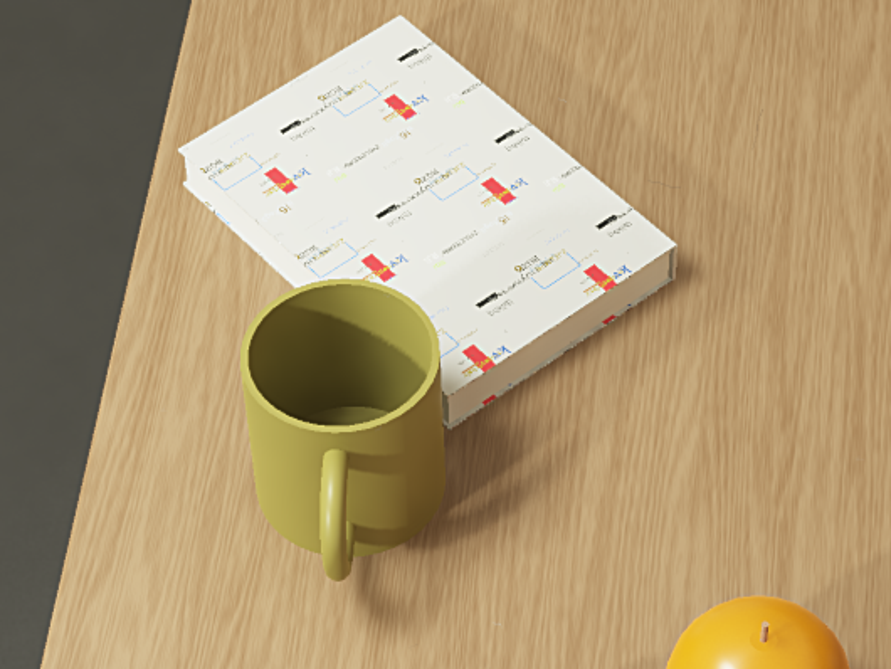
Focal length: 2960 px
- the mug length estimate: 0.12 m
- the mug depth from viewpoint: 1.22 m
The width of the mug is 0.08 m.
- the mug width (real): 0.08 m
